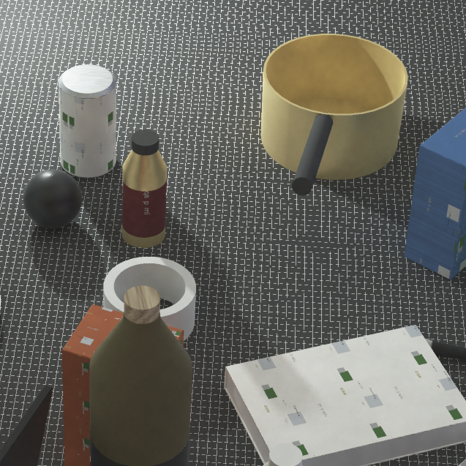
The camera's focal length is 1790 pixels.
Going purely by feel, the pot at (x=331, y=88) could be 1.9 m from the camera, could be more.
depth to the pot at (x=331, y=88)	2.2 m.
